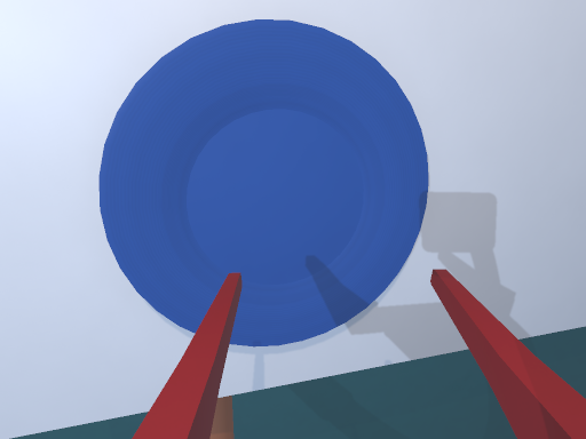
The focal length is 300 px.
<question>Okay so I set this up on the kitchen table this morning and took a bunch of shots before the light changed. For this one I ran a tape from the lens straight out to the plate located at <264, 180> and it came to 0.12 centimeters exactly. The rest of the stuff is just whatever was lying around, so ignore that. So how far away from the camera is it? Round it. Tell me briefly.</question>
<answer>About 21 centimeters, going by the photo. Is 0.12 centimeters a typo?</answer>
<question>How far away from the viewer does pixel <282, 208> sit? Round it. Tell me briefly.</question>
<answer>21 centimeters or so.</answer>
